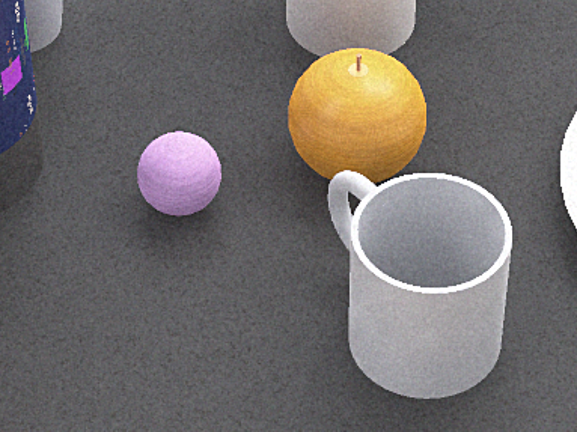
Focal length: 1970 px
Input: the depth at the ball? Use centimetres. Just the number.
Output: 98.7
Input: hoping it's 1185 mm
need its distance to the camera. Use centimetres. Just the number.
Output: 98.7
